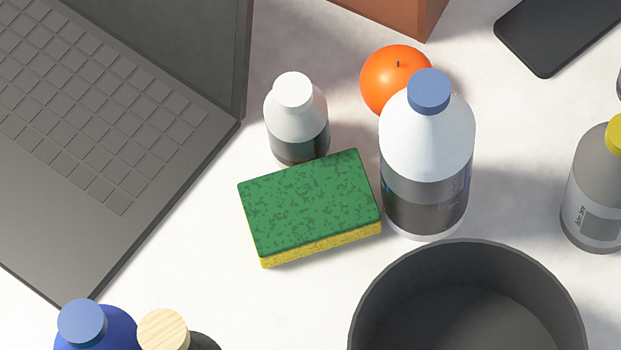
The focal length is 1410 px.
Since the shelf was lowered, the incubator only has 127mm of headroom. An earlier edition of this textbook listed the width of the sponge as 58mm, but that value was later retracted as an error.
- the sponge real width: 70mm
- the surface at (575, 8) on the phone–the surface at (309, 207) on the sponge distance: 295mm
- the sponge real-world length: 99mm
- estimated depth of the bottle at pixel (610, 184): 1015mm
